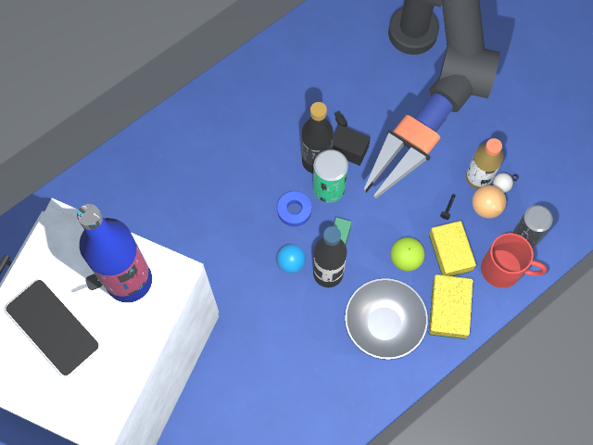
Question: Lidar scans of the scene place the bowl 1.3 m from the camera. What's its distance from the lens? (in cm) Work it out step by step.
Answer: Depth ≈ 130.0 cm (from the question)
No estimate is needed, so the answer is 130.0 cm.
